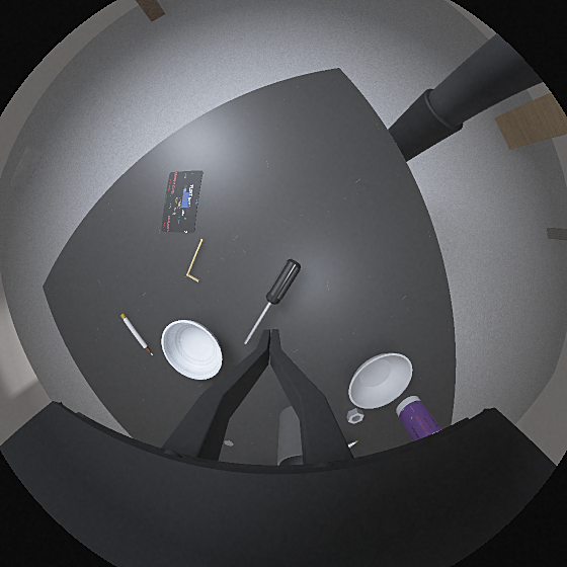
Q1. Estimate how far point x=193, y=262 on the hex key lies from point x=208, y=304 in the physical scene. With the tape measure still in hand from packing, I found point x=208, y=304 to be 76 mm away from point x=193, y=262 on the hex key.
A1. 76 mm.

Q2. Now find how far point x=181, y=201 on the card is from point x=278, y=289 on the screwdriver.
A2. Around 225 mm.

